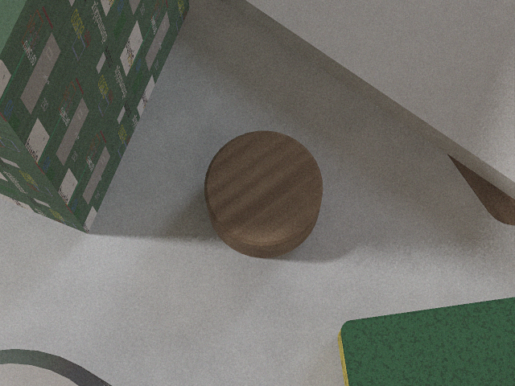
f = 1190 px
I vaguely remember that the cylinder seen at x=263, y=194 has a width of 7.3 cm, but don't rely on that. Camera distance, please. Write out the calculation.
Actual span ≈ 4.0 cm
Endpoints: (204, 194), (322, 194)
Span in pixels = 322 - 204 = 118 px
Distance = focal length · actual span / span in pixels = 1190 · 4.0 / 118 = 40.3 cm
